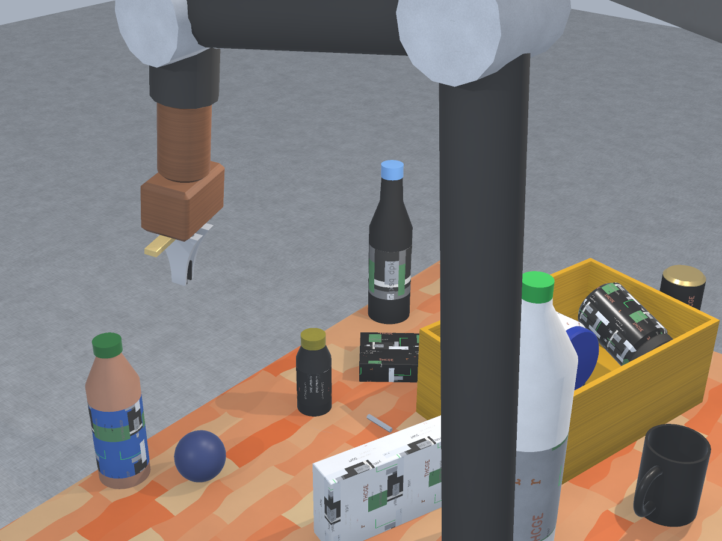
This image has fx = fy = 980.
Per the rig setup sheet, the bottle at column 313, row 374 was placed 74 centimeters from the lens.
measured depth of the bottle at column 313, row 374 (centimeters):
74
